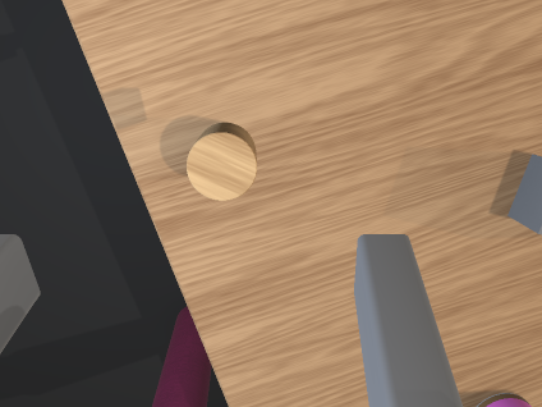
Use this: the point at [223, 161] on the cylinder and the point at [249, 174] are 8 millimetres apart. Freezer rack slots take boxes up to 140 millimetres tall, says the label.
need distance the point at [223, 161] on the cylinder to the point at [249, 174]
8 millimetres
